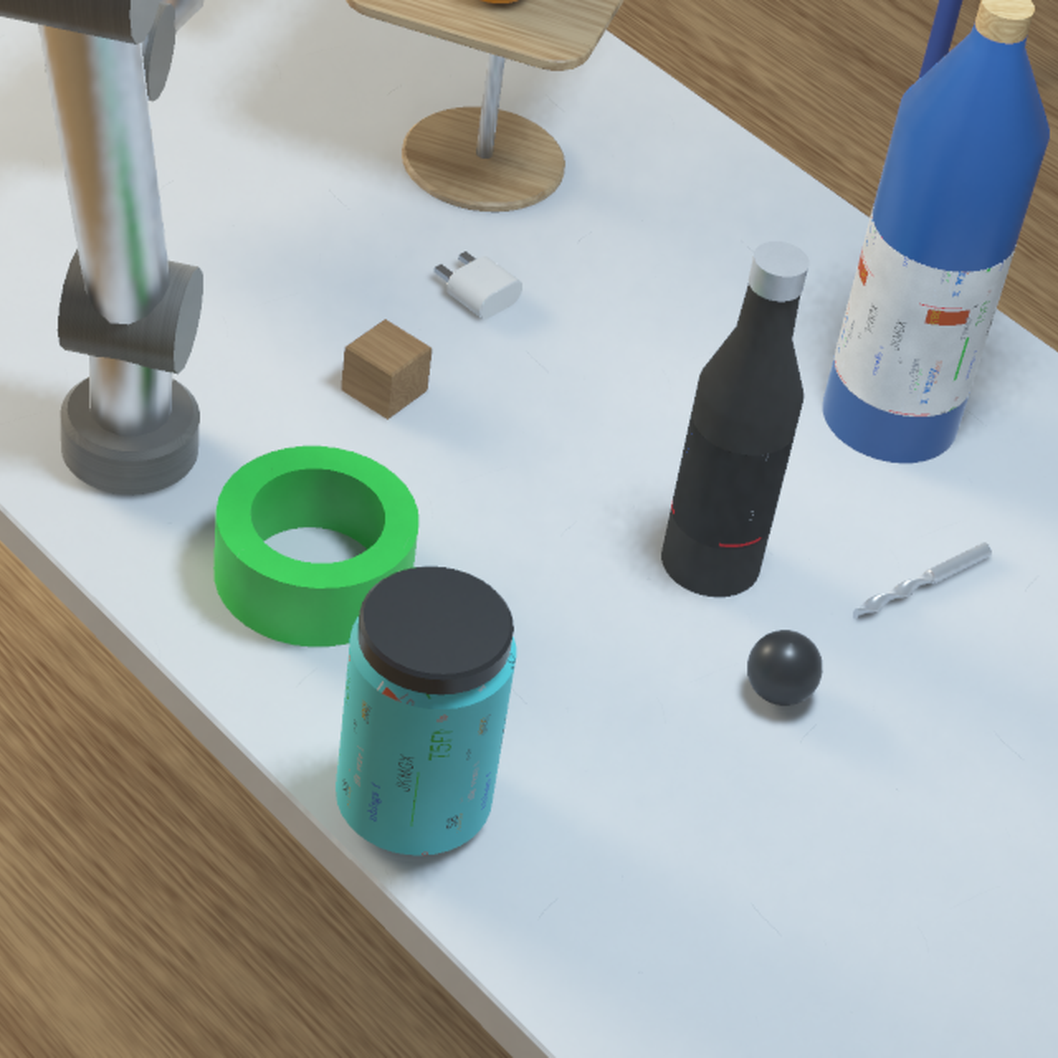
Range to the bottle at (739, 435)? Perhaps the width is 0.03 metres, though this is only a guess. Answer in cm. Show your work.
Real span ≈ 5.8 cm
Edges: (693, 406), (794, 431)
Apparent span = √((794 - 693)² + (431 - 406)²) = 104 px
Focal length ≈ 2590 px
Depth = focal length · real span / apparent span = 2590 · 5.8 / 104 = 144.4 cm
